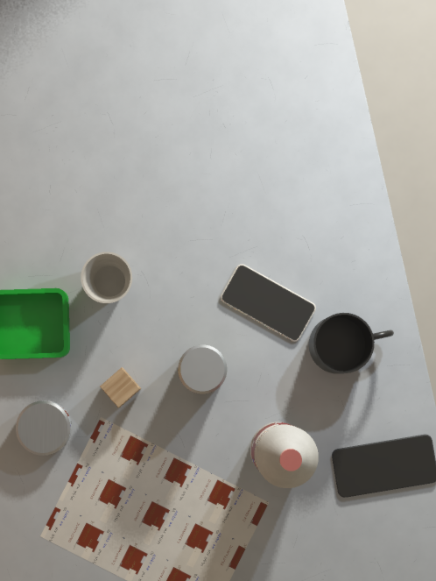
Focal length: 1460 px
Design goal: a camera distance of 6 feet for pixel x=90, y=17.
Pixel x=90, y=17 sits 8 feet from the camera.
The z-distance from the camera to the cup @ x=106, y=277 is 8 feet.
